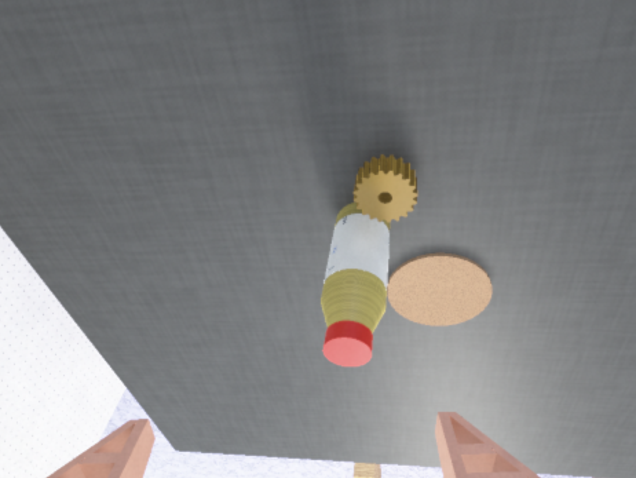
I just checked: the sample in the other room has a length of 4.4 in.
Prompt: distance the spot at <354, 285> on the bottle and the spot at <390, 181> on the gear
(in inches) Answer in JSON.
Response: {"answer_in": 3.1}

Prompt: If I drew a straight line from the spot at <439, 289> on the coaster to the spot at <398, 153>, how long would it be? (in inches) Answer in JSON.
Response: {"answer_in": 5.6}

